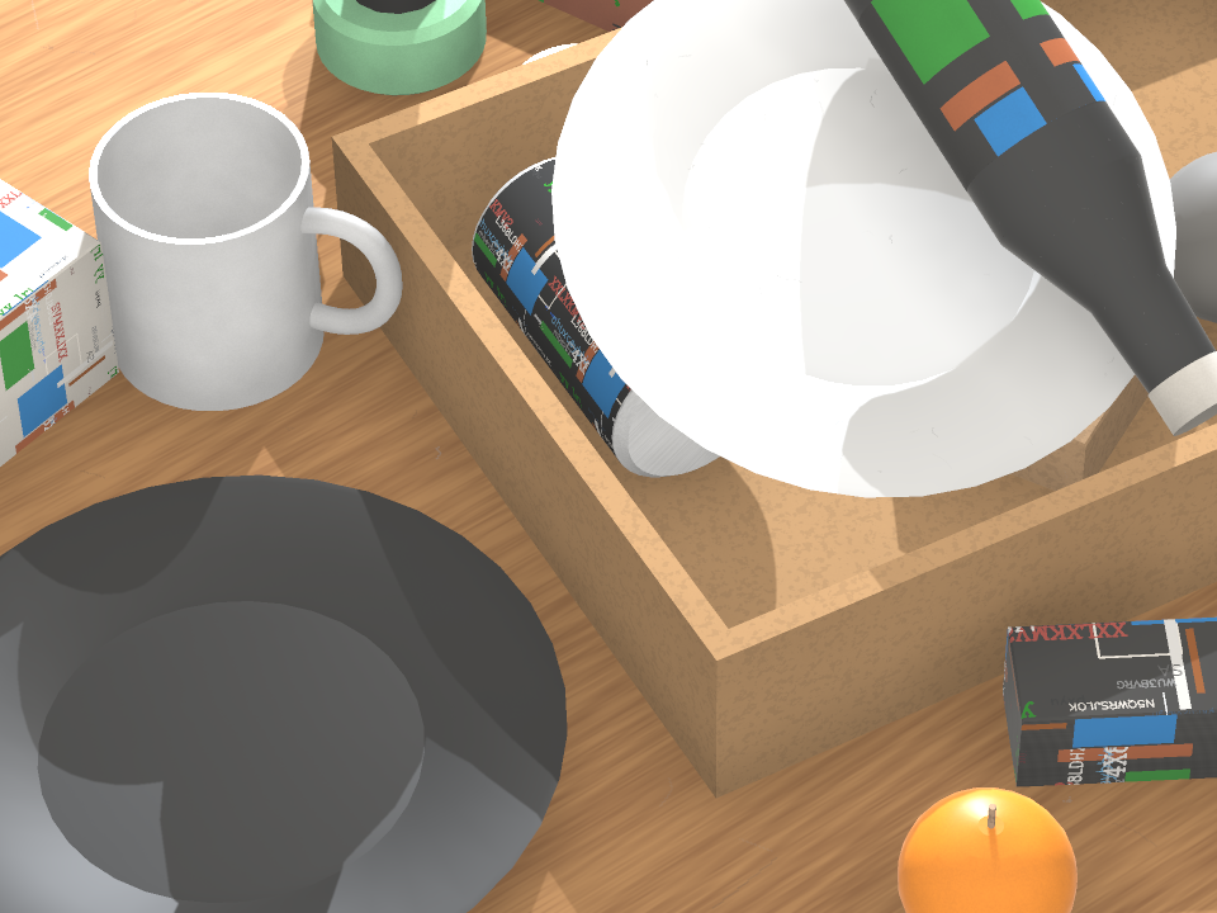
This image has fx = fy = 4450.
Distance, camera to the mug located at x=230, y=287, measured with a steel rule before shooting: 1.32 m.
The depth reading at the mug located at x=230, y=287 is 1.32 m.
